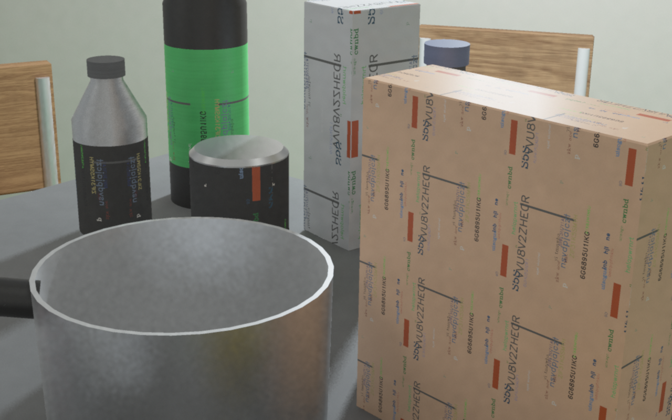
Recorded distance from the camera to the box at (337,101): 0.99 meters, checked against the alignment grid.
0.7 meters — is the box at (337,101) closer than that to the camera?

Nope.

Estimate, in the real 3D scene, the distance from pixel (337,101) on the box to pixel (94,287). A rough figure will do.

0.33 meters.

